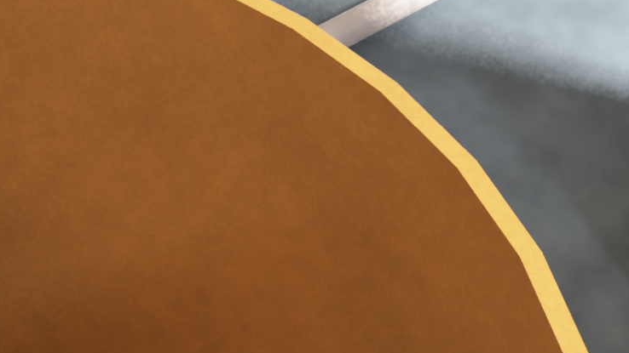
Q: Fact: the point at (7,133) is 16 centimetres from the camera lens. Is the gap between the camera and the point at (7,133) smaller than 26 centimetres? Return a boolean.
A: true
